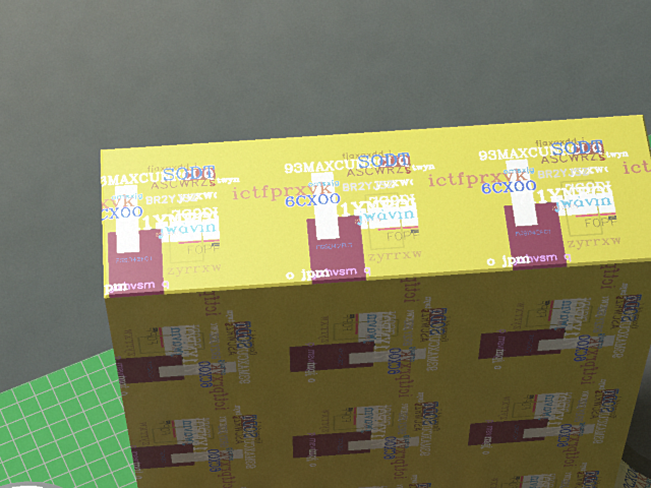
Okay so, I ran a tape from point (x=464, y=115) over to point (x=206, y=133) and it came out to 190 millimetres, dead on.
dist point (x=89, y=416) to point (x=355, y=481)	208 millimetres
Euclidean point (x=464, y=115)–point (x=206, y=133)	190 millimetres
